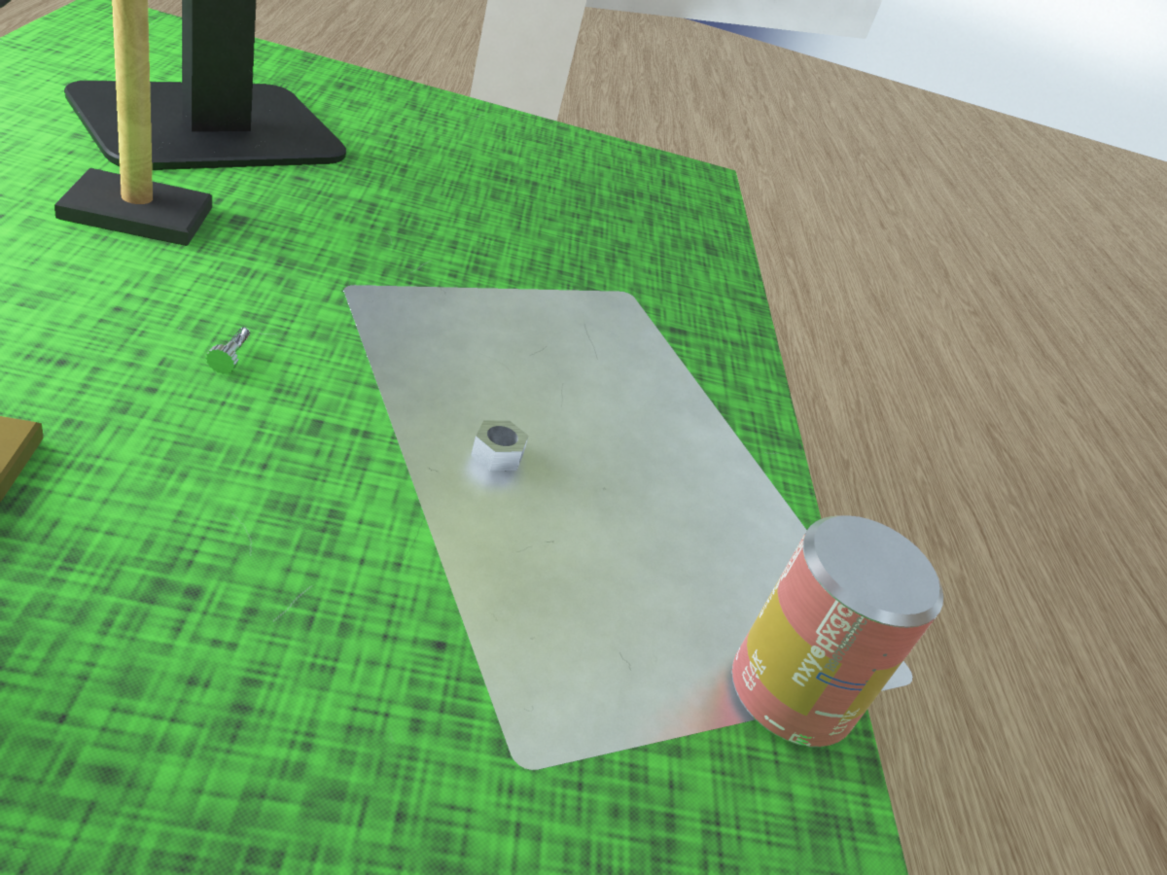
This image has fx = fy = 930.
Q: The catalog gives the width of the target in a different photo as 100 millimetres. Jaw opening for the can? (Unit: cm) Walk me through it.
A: Depth ≈ 47.0 cm
Edges: (775, 587), (891, 675)
Size in pixels = √((891 - 775)² + (675 - 587)²) = 146 px
True size = depth × size in pixels / focal length = 47.0 × 146 / 930 = 7.4 cm
